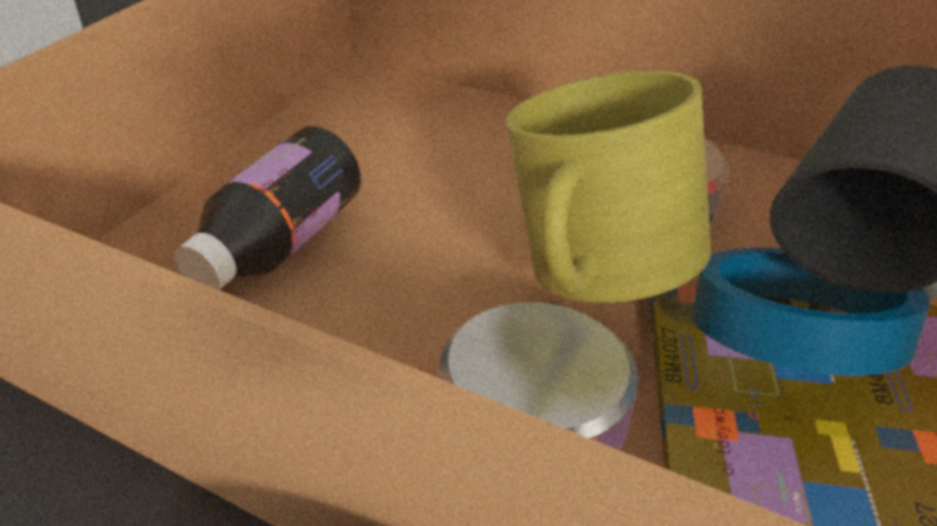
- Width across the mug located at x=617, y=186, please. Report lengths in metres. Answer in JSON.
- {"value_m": 0.08}
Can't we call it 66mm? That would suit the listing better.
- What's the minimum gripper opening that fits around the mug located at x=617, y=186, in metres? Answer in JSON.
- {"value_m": 0.08}
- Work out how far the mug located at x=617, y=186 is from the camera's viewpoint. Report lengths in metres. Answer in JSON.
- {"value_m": 0.332}
